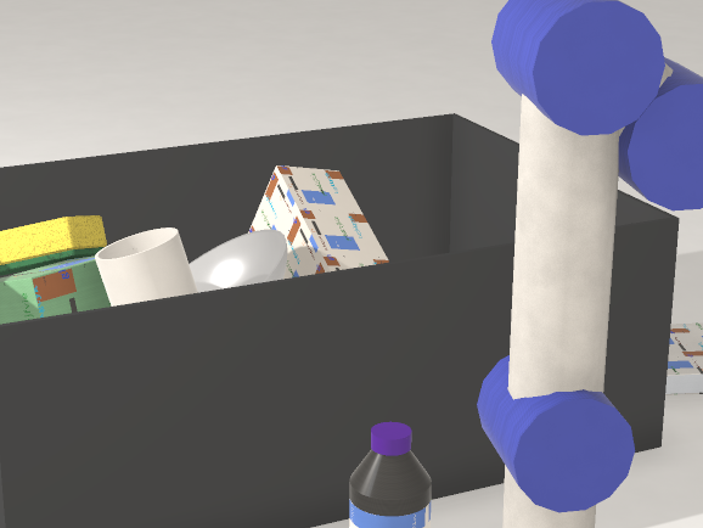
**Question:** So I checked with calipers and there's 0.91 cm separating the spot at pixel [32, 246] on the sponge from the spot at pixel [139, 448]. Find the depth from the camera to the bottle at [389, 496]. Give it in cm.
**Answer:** About 113.9 cm.

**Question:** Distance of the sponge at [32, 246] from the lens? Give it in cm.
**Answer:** About 138.9 cm.

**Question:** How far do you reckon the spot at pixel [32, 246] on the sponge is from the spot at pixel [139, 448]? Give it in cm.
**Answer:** That 0.91 cm doesn't fit this picture. I'd estimate 27.7 cm.

